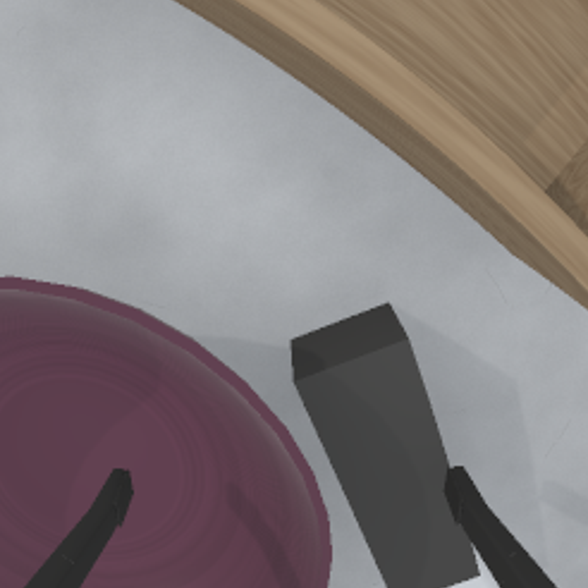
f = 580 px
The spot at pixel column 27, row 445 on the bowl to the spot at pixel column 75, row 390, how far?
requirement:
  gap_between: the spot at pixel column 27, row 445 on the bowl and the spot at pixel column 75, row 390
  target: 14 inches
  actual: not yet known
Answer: The distance is about 1.3 inches.
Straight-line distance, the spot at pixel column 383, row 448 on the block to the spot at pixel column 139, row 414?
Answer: Roughly 3.2 inches in a straight line.
